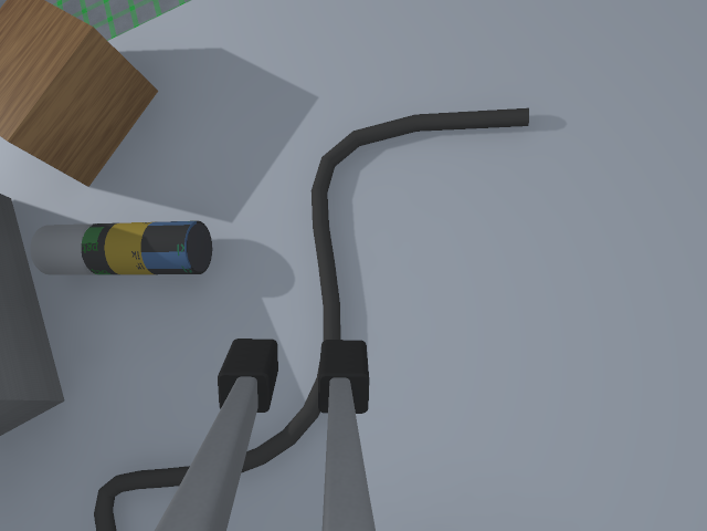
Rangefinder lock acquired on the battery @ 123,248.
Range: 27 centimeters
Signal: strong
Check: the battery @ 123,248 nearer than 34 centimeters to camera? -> Yes.
